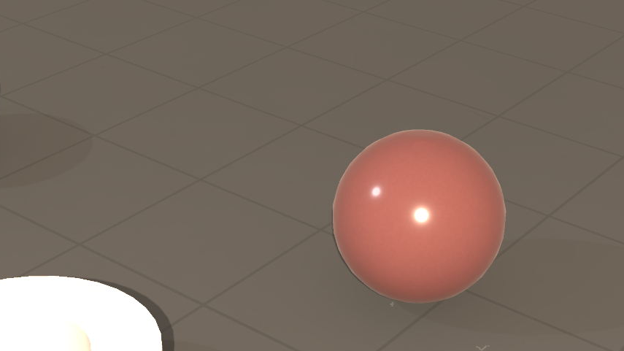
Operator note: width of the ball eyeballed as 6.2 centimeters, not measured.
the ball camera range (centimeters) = 26.6
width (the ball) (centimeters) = 4.1
